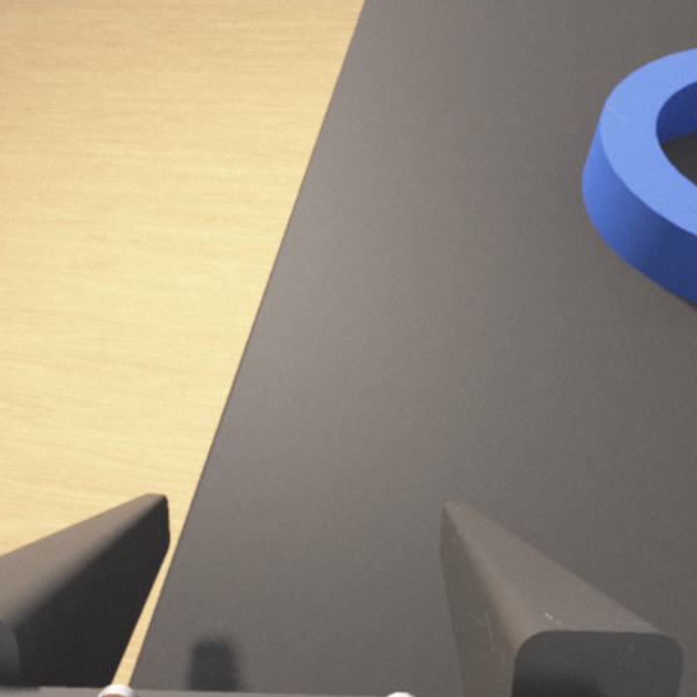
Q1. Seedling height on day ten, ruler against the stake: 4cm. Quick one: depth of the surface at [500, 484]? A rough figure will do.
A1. Roughly 15cm.

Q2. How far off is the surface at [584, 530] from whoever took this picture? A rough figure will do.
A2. Roughly 14cm.

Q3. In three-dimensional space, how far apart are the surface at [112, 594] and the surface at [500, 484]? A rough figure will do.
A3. Roughly 10cm.

